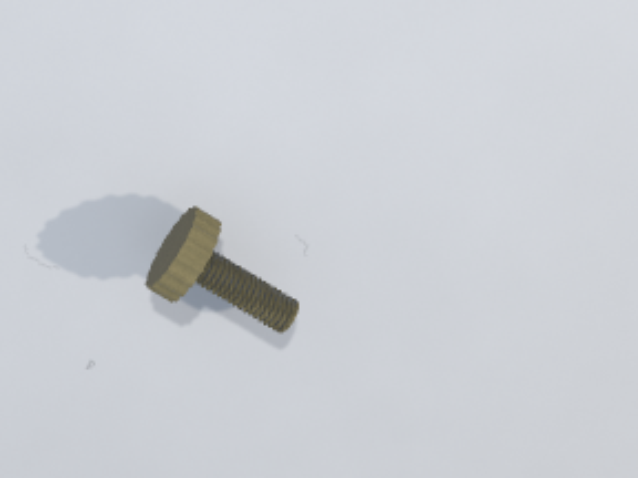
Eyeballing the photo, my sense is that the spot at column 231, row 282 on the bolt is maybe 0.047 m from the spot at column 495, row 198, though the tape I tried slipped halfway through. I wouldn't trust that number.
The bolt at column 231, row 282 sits 0.196 m from the camera.
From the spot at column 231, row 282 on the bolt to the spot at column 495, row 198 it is 0.059 m.
